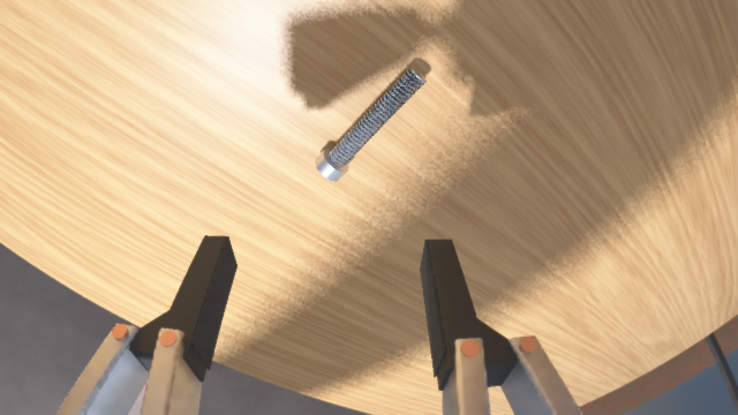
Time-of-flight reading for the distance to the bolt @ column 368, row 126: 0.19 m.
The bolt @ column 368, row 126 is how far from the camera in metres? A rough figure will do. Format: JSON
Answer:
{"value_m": 0.19}
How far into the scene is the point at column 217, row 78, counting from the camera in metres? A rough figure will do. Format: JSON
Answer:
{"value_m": 0.18}
